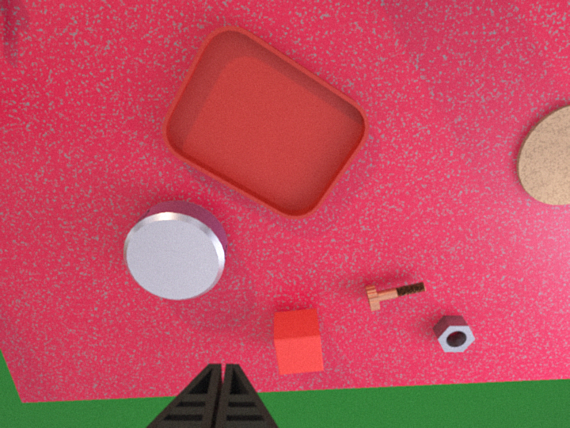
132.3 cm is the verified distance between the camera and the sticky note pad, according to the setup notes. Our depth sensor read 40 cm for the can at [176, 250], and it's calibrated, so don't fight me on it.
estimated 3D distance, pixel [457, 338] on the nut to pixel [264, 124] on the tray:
32.9 cm
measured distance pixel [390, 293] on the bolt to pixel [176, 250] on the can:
22.6 cm
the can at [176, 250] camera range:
40 cm
